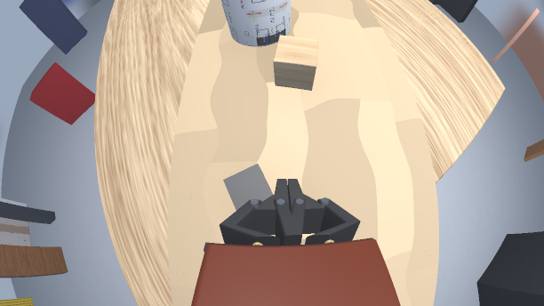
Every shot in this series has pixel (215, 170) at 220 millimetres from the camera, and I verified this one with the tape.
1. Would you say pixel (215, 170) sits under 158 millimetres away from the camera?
no
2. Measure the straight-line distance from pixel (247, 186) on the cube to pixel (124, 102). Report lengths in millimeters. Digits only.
269
